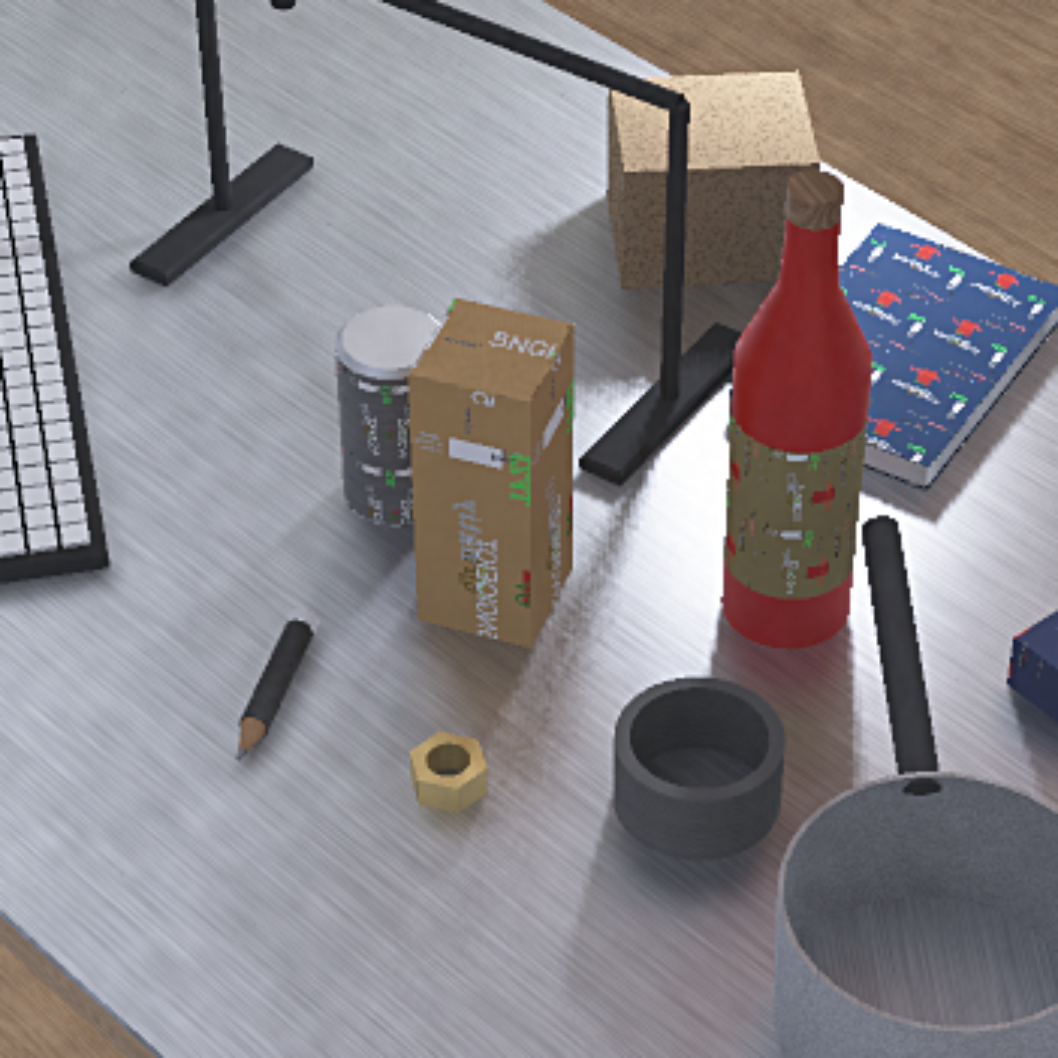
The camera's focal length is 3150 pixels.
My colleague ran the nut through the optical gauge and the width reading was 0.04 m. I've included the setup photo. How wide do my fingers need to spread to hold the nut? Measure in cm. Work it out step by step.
Actual size ≈ 4.0 cm (as stated)
There's nothing to calculate: the width is 4.0 cm.
